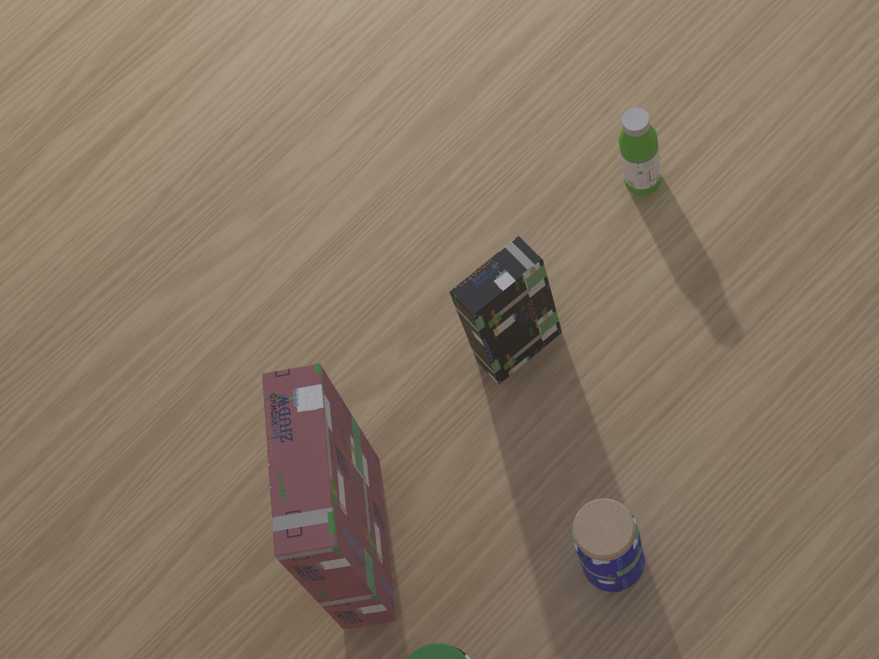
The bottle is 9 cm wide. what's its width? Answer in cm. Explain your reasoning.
True span ~ 9.0 cm (given)
There's nothing to calculate: the width is 9.0 cm.
